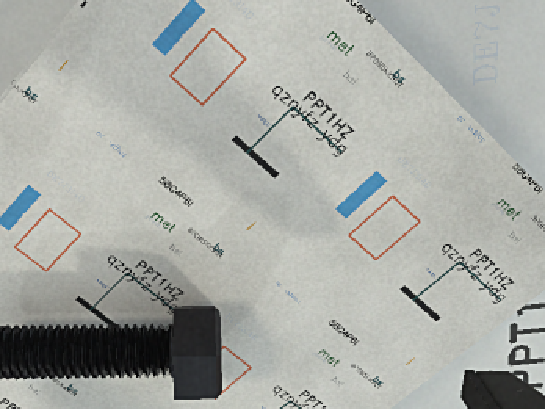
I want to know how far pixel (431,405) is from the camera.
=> 208 millimetres
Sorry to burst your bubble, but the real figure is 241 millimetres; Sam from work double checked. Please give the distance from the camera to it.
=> 241 millimetres
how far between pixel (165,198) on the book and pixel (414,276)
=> 69 millimetres
